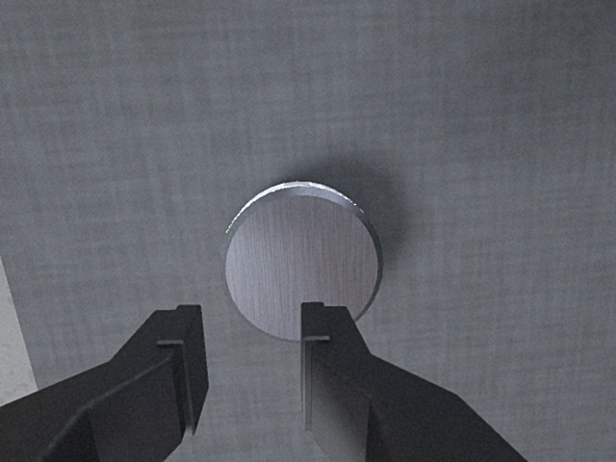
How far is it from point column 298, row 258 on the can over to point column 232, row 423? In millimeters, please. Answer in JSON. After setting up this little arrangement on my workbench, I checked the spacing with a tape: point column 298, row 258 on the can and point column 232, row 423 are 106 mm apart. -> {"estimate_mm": 106}
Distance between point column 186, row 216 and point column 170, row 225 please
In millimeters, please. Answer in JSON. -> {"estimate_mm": 8}
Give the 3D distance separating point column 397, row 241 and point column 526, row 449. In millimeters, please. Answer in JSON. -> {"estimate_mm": 145}
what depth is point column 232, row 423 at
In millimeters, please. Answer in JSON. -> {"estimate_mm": 183}
